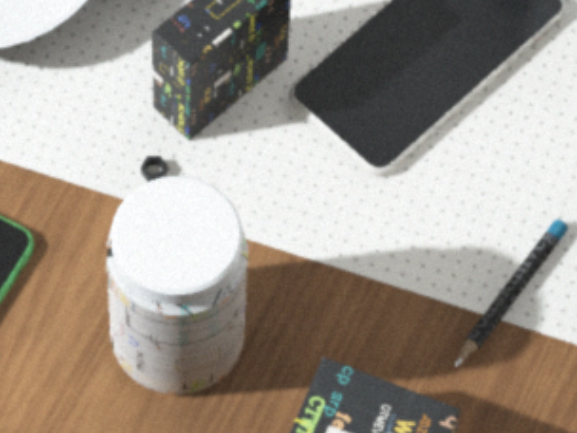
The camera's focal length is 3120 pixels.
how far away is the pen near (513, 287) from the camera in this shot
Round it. ~1.6 meters
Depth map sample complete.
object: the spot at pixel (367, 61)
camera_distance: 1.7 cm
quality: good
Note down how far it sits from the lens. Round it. Roughly 1.7 meters. The 1.7 cm figure must have the wrong number or unit.
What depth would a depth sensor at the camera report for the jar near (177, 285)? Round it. ~1.5 meters
